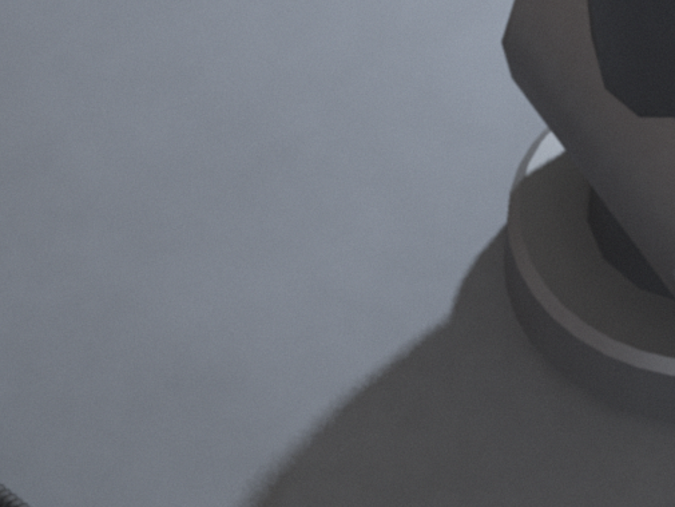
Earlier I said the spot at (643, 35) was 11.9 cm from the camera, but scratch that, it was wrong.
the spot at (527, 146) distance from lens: 119.1 cm
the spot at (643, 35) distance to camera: 99.6 cm
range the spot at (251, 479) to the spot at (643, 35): 21.7 cm
